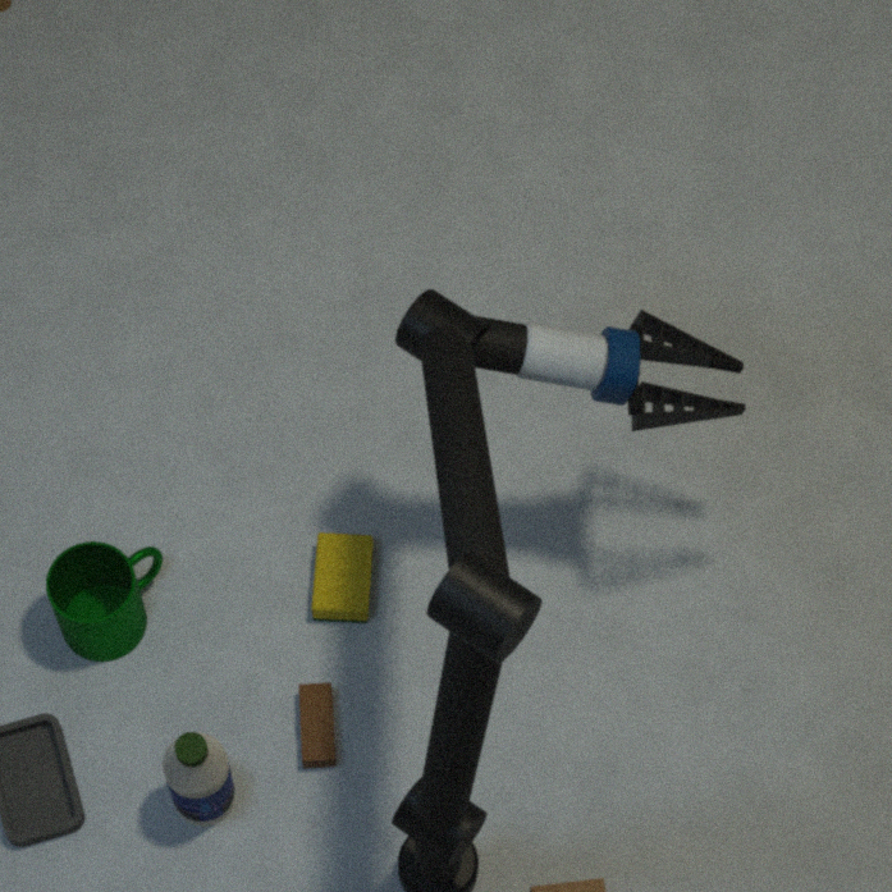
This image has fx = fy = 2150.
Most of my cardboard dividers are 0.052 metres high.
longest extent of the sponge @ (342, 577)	0.1 metres
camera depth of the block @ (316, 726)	2.1 metres
